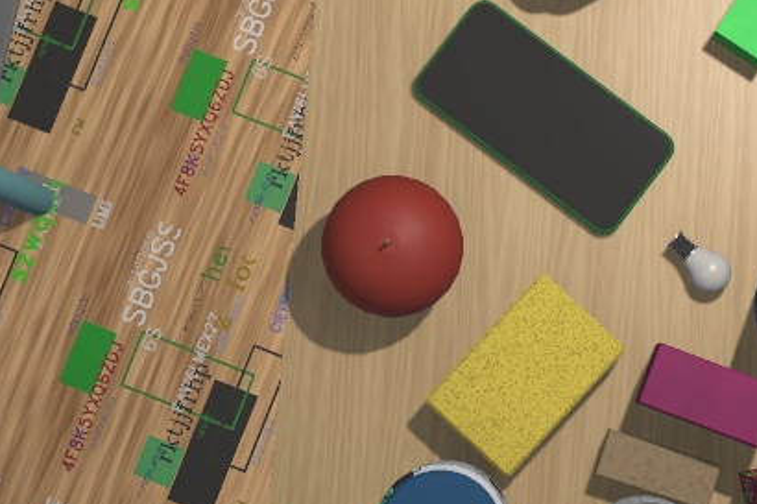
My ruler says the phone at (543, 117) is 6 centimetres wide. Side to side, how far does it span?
6 centimetres.
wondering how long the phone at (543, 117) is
13 centimetres.
